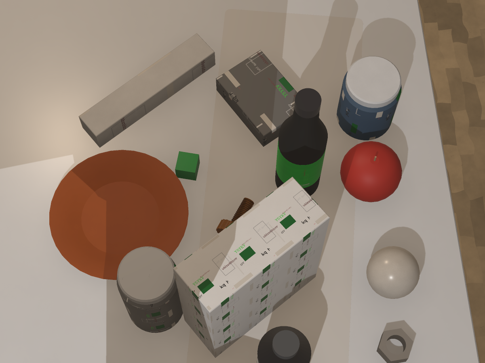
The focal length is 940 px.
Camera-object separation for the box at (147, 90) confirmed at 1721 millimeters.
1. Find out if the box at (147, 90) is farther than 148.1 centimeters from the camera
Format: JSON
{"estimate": true}
